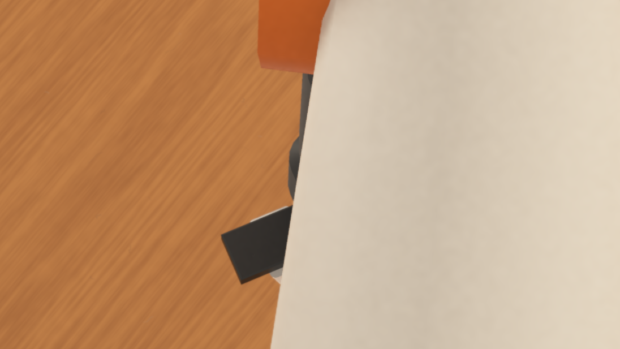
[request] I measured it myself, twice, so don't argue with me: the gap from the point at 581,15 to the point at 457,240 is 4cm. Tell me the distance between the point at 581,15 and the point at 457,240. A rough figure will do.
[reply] 4cm
